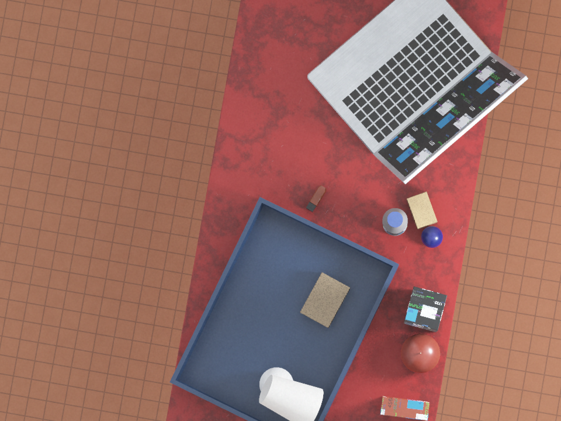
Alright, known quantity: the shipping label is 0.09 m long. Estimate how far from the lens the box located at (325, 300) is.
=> 4.83 m
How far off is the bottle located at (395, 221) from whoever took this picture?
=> 4.74 m
